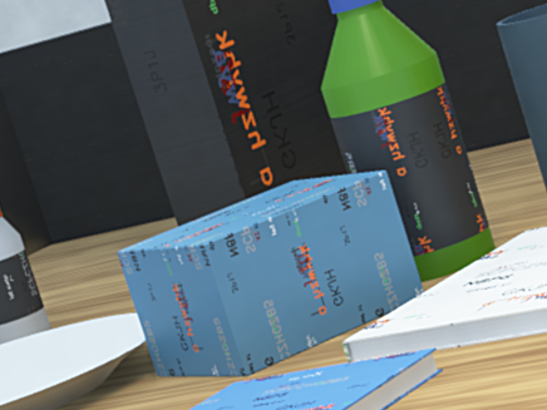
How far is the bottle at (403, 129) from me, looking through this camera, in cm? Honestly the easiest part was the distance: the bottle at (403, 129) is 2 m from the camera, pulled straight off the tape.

200

